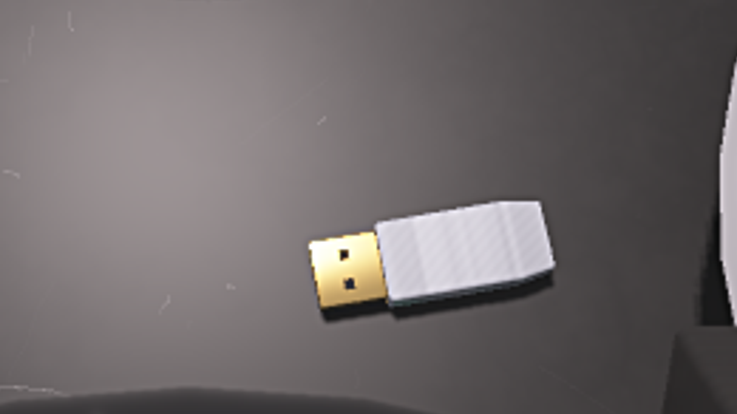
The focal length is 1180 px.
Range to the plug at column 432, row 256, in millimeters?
207mm
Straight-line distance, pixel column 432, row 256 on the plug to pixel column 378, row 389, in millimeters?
25mm
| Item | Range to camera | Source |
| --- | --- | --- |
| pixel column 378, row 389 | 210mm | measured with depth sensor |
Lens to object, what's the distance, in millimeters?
210mm
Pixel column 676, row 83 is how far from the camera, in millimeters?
227mm
